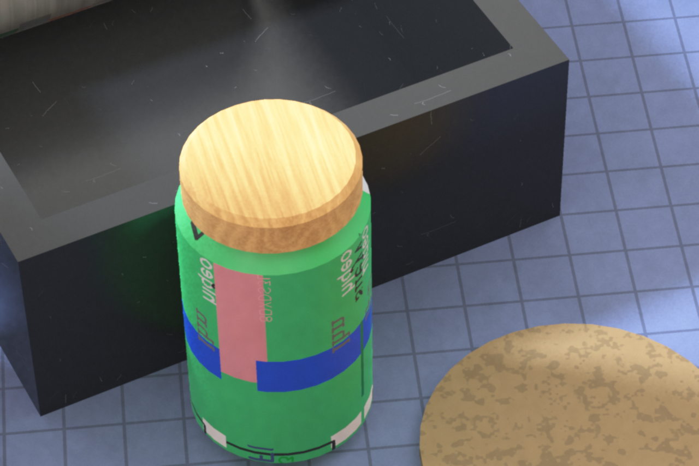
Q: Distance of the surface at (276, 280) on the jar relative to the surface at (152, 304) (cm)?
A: 8.7 cm
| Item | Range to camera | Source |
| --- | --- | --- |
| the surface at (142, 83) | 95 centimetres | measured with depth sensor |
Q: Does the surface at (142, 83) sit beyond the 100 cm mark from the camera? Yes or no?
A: No
